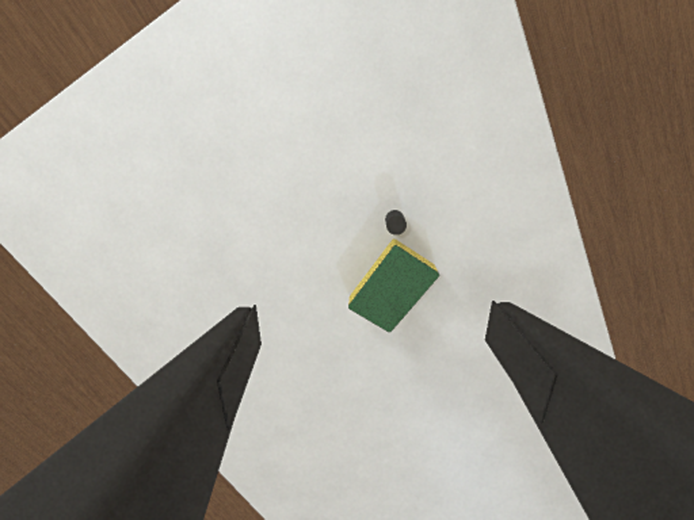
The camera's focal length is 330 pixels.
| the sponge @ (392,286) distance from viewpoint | 337 mm |
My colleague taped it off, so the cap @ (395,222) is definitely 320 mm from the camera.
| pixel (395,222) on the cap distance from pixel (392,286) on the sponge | 69 mm |
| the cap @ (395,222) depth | 320 mm |
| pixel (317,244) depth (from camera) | 358 mm |
